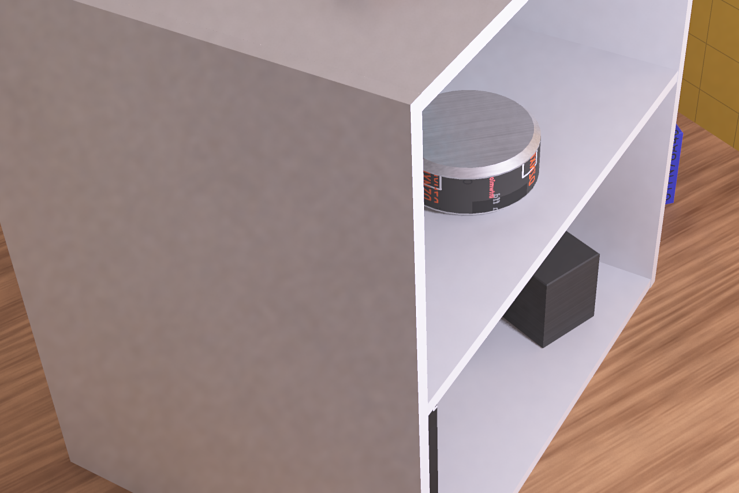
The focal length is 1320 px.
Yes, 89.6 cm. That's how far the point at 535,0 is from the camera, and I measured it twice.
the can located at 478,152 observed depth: 75.3 cm
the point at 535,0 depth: 89.6 cm
